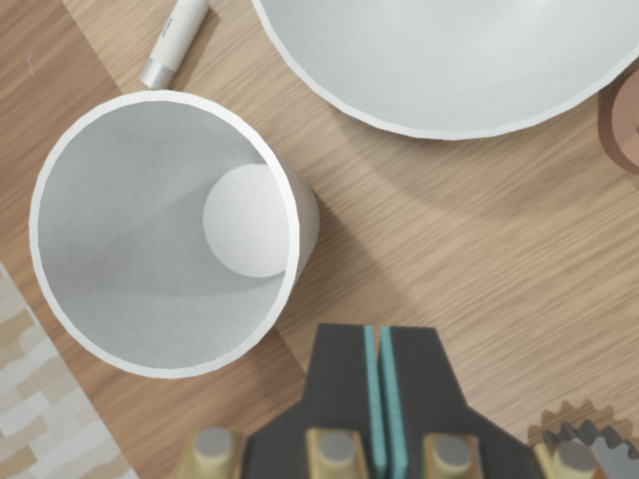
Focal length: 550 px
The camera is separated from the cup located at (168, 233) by 0.25 meters.
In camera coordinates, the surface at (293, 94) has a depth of 0.27 meters.
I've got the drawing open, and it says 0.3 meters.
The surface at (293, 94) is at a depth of 0.3 meters.
